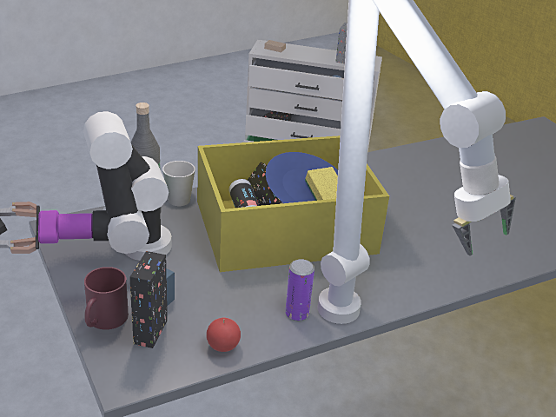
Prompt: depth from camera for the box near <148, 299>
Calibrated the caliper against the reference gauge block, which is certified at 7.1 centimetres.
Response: The depth at the box near <148, 299> is 148 centimetres.

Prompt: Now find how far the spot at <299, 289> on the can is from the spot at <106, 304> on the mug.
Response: The distance from the spot at <106, 304> on the mug to the spot at <299, 289> on the can is 40 centimetres.

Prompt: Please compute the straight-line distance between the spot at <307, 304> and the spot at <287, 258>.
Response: Between the spot at <307, 304> and the spot at <287, 258>, the distance is 20 centimetres.

